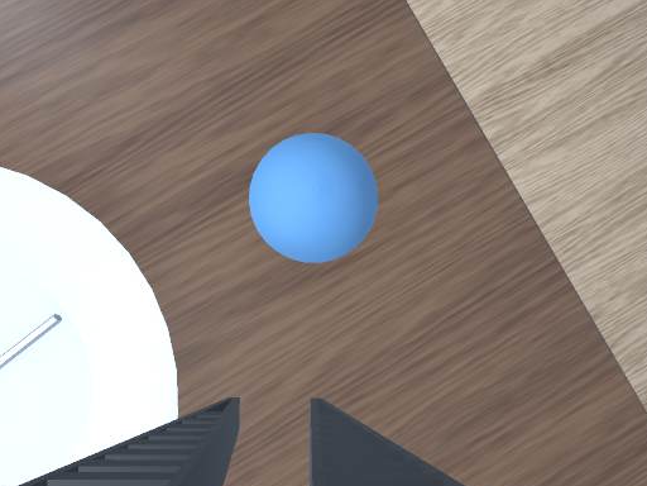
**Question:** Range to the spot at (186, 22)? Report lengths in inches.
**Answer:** 5.7 in, roughly.

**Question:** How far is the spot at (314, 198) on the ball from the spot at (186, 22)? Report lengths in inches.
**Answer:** Roughly 3.9 in in a straight line.

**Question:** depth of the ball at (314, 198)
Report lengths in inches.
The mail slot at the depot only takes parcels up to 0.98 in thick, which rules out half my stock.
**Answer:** It's 4.1 in away.

